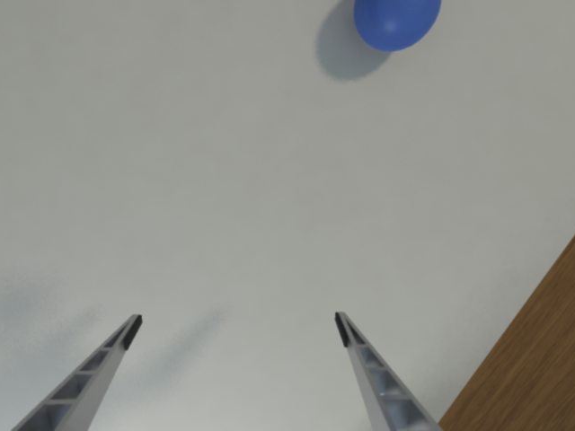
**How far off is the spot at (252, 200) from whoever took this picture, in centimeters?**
23.7 cm

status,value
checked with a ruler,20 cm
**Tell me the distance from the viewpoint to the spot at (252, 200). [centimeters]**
20 cm

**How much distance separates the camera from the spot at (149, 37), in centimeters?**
16.9 cm

